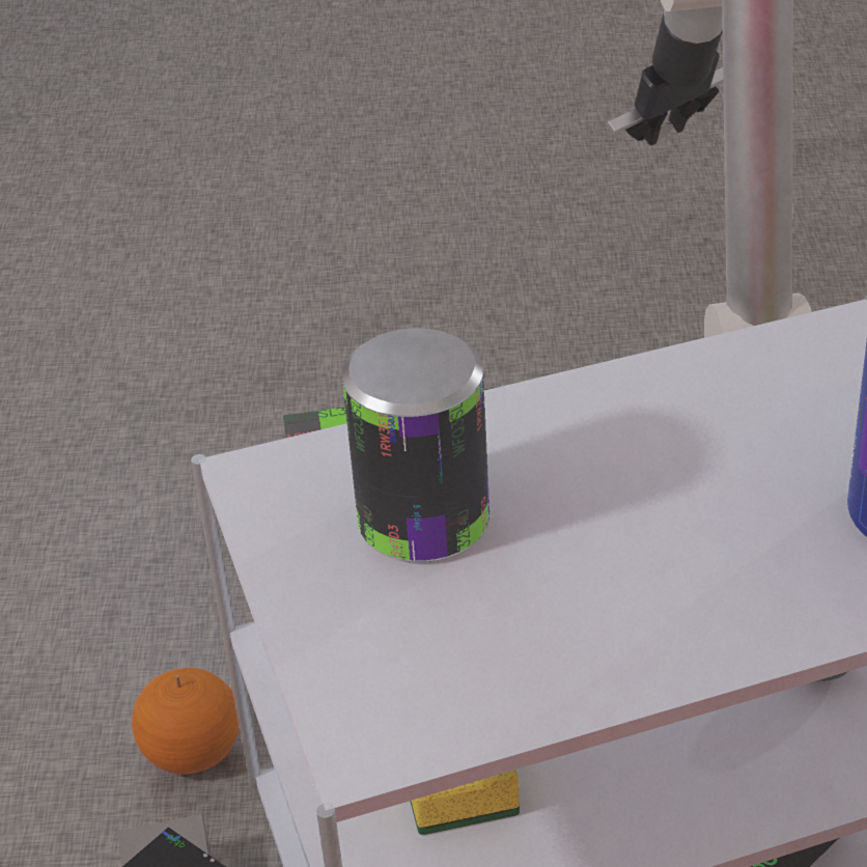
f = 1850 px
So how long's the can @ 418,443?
around 126 millimetres
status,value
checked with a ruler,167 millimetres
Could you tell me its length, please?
167 millimetres
